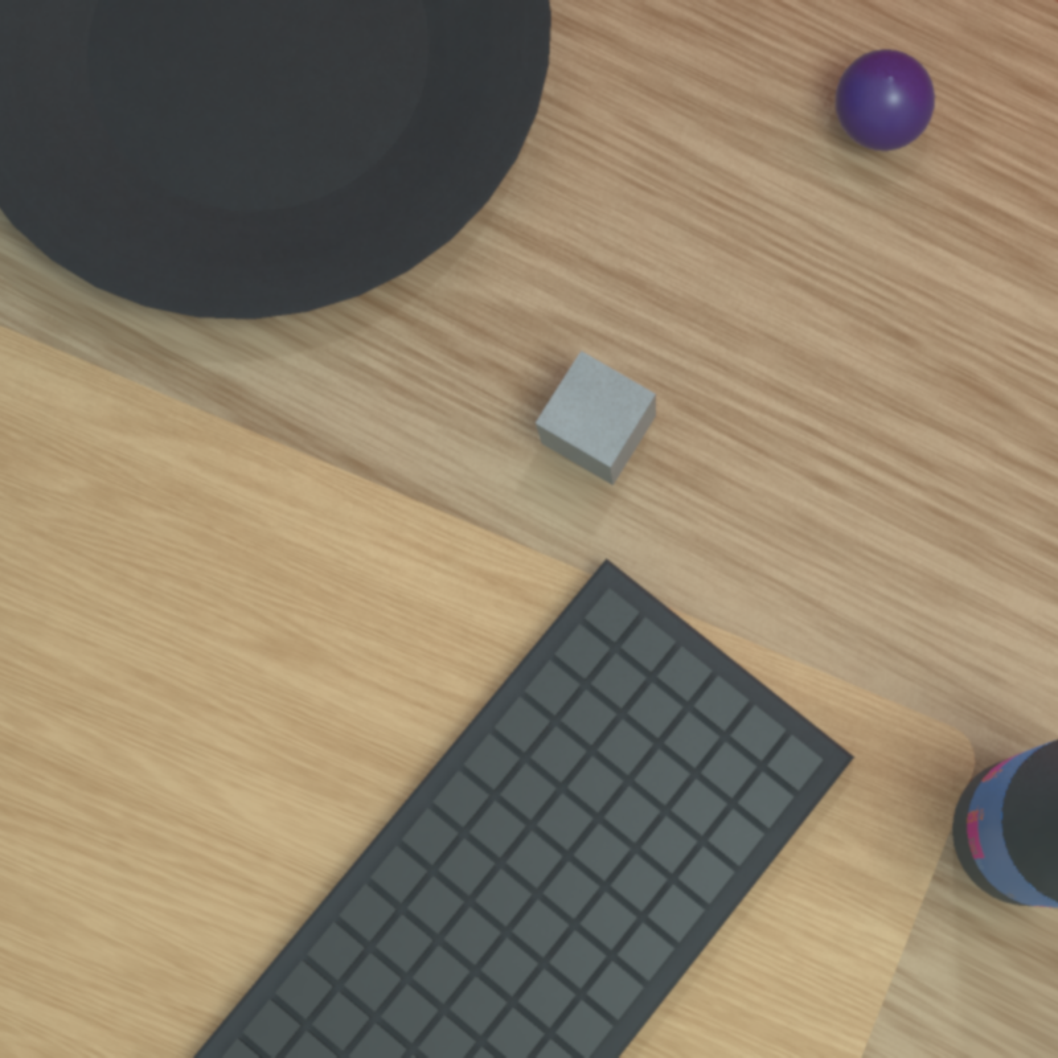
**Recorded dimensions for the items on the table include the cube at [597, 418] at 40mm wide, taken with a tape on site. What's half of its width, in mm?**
20mm

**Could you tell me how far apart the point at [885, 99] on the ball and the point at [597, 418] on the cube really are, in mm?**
Approx. 182mm

